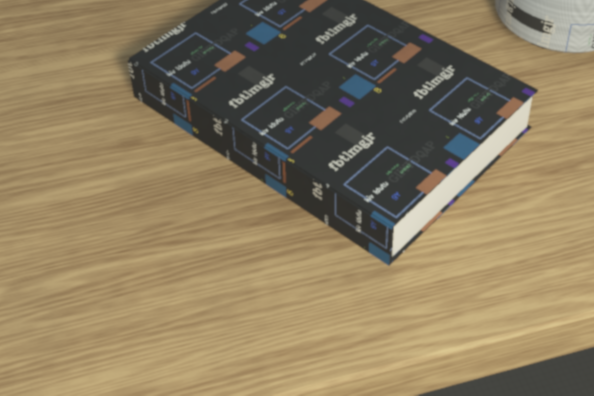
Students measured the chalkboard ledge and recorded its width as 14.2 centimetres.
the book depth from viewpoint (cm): 53.4
